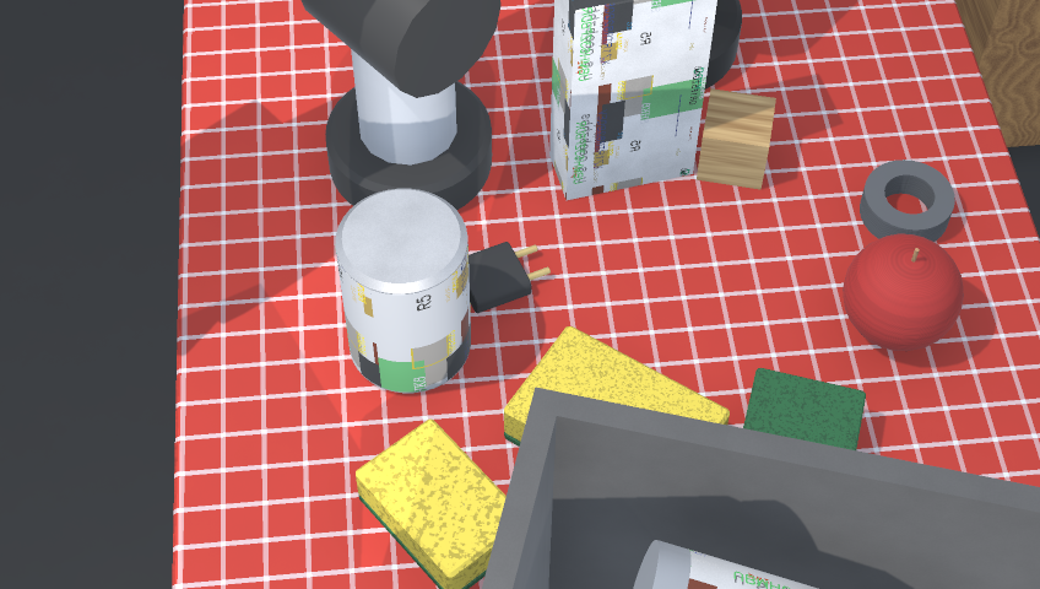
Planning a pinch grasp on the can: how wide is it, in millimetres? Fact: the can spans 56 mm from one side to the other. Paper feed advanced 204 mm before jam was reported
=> 56 mm
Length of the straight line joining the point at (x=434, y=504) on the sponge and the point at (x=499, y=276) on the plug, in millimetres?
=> approximately 135 mm
